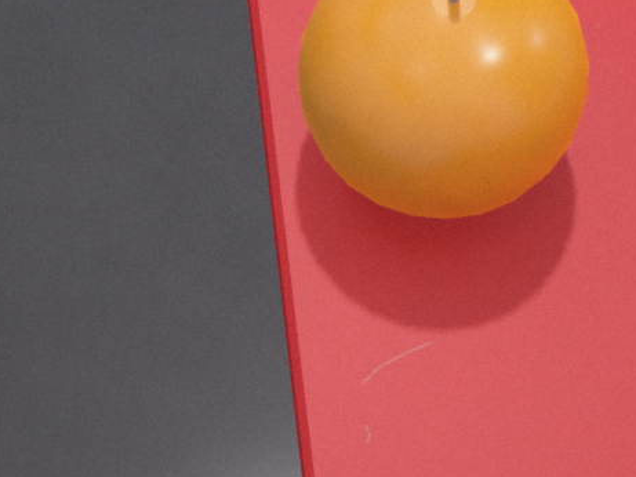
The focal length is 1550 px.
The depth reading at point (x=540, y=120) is 33 cm.
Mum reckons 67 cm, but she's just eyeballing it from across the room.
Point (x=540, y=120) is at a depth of 33 cm.
